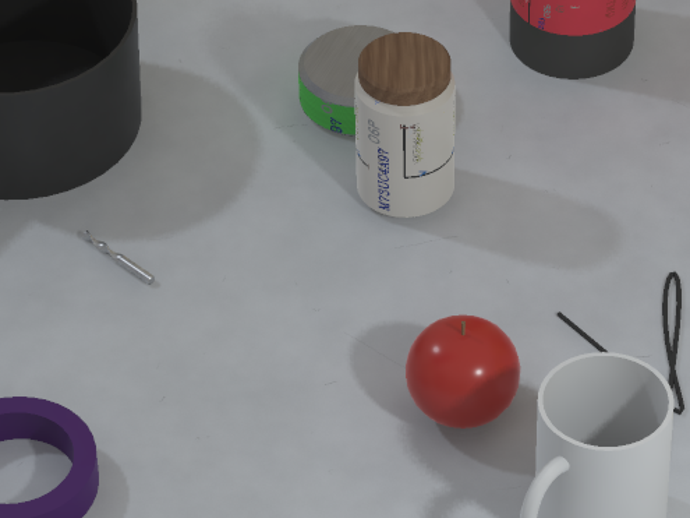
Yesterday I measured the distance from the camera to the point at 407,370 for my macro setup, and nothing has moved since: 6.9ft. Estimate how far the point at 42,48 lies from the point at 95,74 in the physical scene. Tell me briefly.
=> The 3D distance between the point at 95,74 and the point at 42,48 comes to 0.5ft.
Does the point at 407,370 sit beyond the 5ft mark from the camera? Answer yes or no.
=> yes
